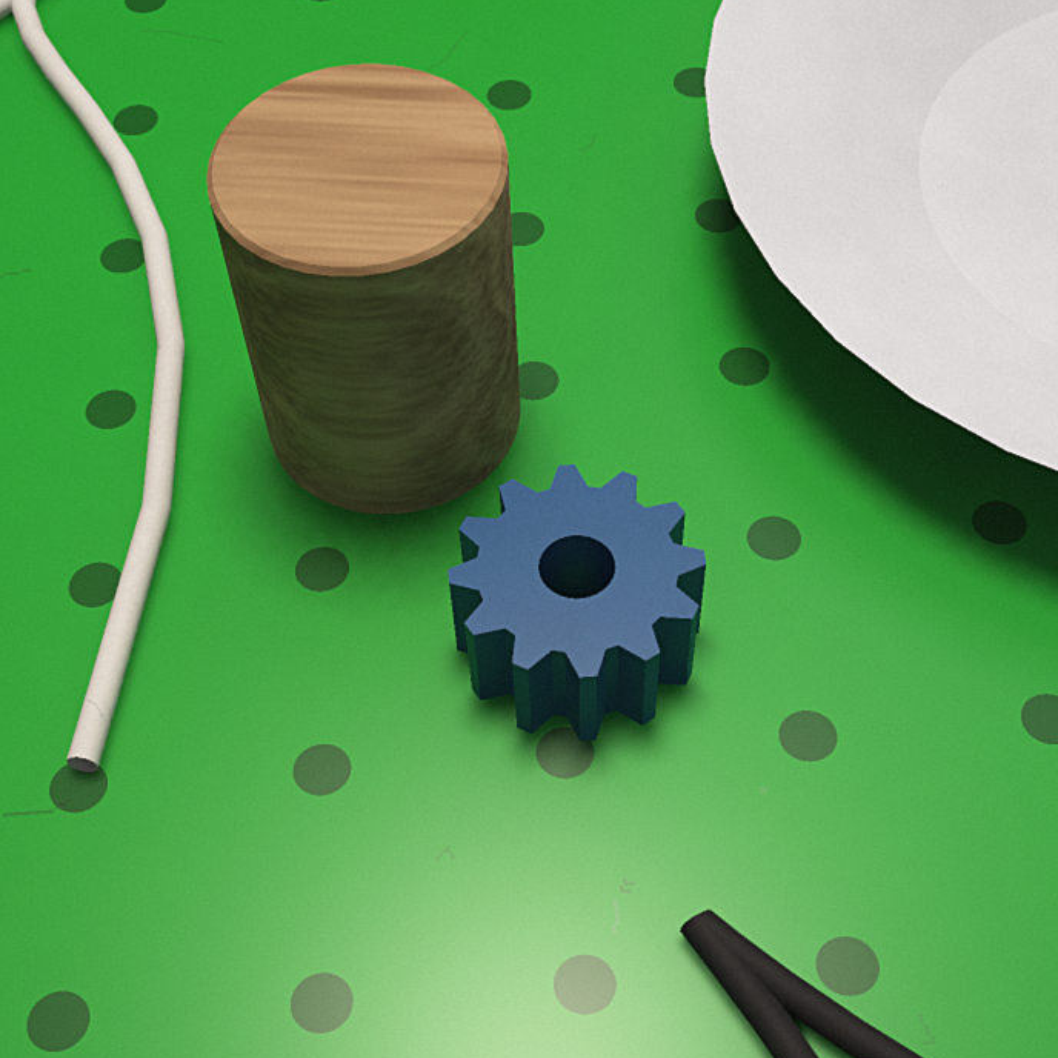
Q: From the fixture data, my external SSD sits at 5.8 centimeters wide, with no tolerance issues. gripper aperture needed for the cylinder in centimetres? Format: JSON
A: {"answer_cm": 3.8}
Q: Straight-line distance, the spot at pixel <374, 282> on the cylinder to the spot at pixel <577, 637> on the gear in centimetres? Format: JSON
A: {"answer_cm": 5.2}
